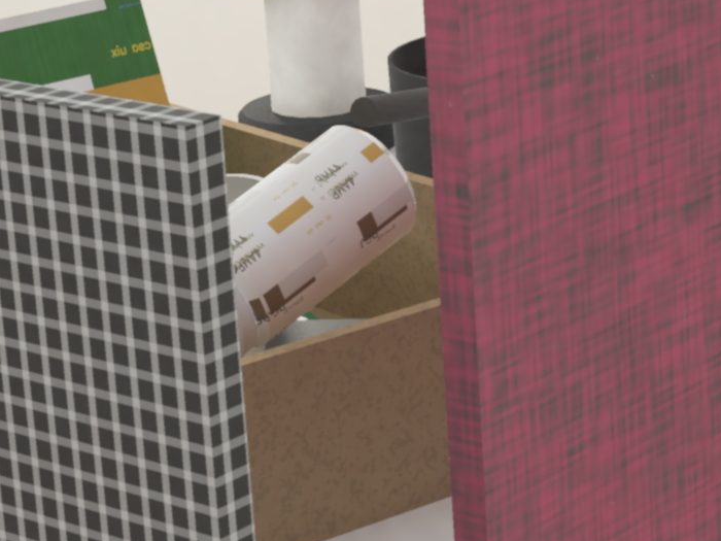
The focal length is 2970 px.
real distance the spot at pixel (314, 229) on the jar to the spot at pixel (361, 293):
30 cm
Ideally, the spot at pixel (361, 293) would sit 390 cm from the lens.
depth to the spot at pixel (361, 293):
206 cm
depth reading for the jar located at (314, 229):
177 cm
